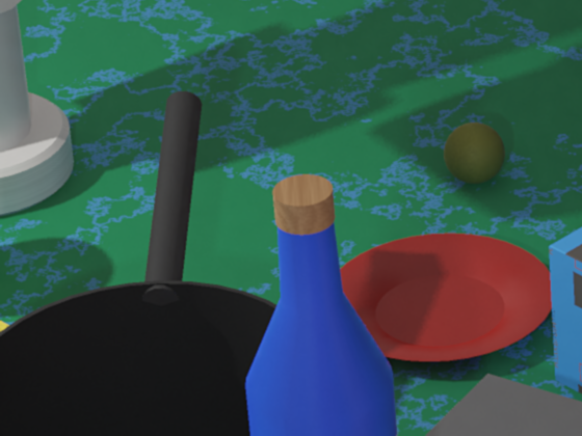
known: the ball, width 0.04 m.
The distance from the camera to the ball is 2.57 m.
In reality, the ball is 0.04 m wide.
